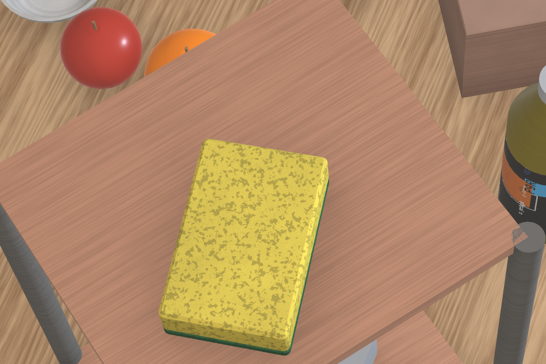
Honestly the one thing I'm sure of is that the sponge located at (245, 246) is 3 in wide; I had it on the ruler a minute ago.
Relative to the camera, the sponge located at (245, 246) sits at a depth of 39 in.
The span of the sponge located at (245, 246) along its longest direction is 5 in.
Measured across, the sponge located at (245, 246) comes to 3 in.
